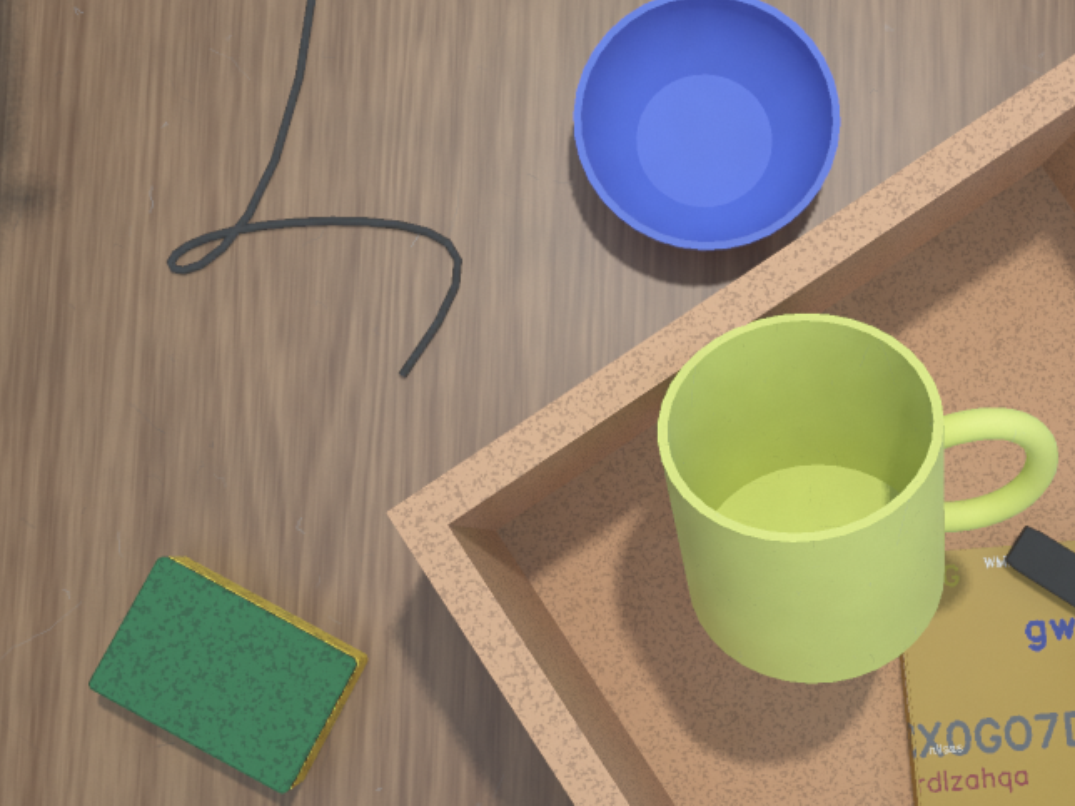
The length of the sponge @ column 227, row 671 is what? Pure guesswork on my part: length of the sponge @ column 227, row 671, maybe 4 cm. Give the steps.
Distance ~ 67.4 cm
Edges: (126, 616), (331, 728)
Size in the image = sqrt((331 - 126)**2 + (728 - 616)**2) = 234 px
Focal length ~ 1740 px
Actual size = distance * size in the image / focal length = 67.4 * 234 / 1740 = 9.1 cm
